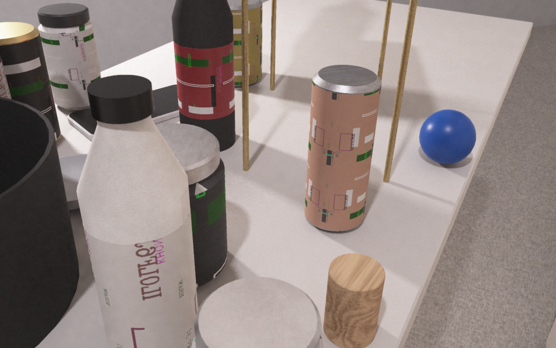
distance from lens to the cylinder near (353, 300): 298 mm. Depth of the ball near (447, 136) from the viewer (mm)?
481 mm
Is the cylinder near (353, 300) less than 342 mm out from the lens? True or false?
true
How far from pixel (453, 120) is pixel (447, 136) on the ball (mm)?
16 mm
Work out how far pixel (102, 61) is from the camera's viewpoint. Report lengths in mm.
2514 mm
